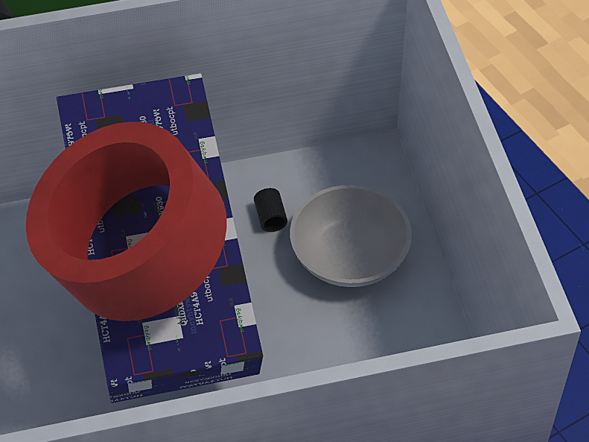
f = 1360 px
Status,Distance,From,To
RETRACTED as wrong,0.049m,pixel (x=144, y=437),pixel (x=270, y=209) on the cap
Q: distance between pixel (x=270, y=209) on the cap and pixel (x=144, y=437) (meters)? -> 0.285m.
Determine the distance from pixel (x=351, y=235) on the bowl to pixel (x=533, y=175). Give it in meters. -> 0.146m.
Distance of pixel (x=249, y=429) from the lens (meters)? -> 0.713m.
